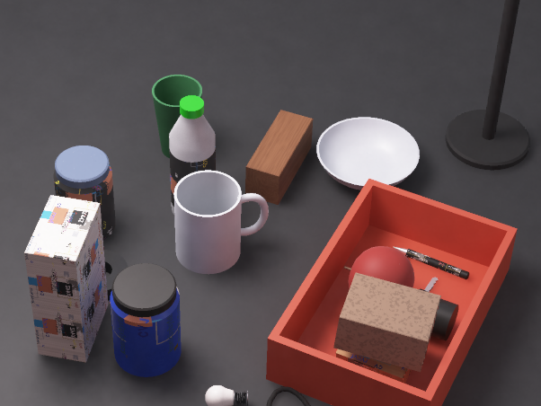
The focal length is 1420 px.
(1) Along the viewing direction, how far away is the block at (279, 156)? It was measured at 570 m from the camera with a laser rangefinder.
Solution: Roughly 1.88 m. The 570 m figure must have the wrong number or unit.
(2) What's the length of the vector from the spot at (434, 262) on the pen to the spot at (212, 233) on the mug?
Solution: About 0.29 m.
